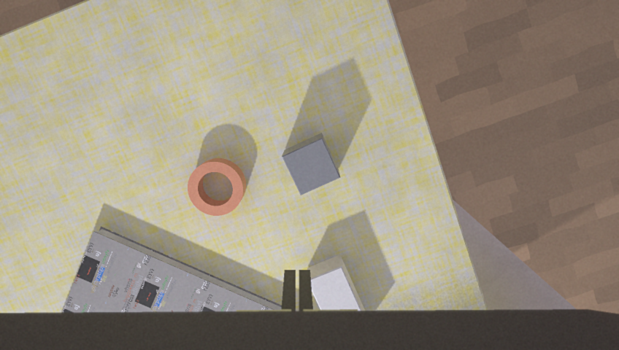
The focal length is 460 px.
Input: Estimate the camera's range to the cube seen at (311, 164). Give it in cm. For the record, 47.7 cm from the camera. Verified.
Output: It's 47.7 centimetres, as stated.
